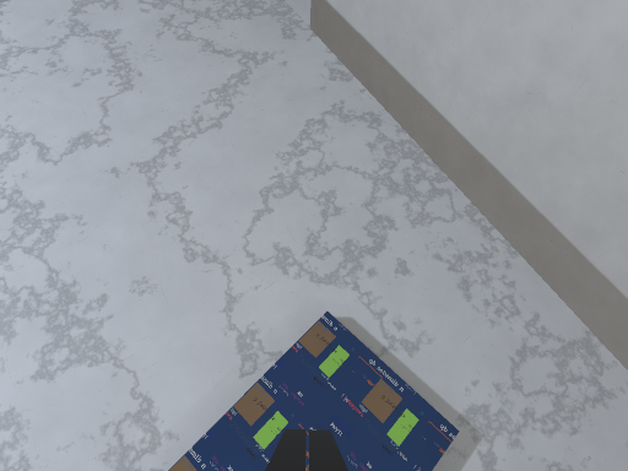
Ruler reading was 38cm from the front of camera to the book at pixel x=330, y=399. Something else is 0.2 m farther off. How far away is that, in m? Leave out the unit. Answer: 0.58
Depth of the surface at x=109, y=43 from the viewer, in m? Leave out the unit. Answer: 0.65
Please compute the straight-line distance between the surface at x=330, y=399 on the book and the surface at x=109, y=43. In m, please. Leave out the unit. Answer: 0.622
